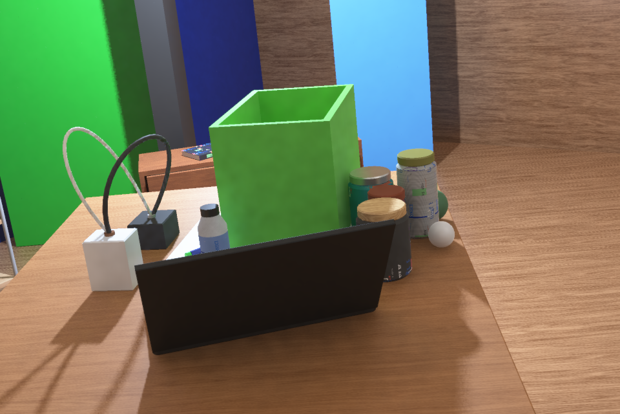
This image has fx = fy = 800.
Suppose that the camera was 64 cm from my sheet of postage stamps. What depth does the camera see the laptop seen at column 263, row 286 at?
99.5 cm
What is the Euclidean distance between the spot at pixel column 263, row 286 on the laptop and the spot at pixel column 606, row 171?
336.3 cm
